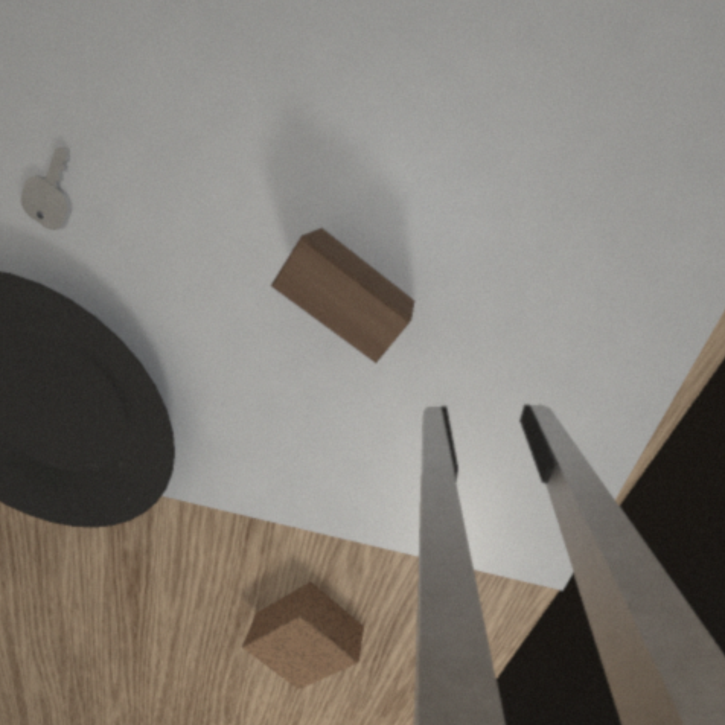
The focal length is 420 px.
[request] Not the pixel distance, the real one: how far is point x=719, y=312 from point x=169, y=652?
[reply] Around 47.3 cm.
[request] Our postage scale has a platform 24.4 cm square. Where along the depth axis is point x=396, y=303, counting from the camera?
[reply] Around 18.8 cm.
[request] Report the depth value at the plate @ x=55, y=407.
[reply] Around 27.3 cm.
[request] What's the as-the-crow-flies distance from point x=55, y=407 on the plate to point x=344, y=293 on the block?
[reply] Around 21.3 cm.
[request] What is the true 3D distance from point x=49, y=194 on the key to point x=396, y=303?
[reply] Around 18.1 cm.
